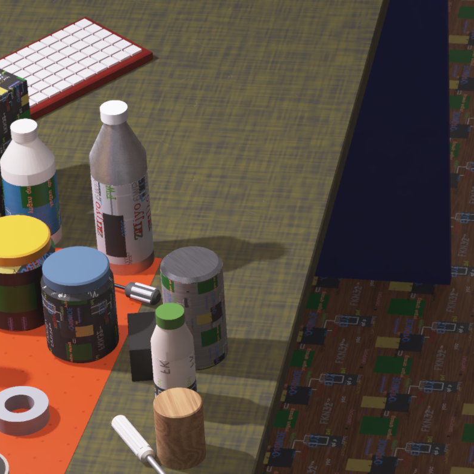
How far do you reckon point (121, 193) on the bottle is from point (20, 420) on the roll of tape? 0.31 m
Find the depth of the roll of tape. 3.2 m
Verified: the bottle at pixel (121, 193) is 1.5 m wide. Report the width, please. That 1.5 m doesn't fit this picture. I'd estimate 0.06 m.
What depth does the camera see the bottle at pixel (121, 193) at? 3.37 m
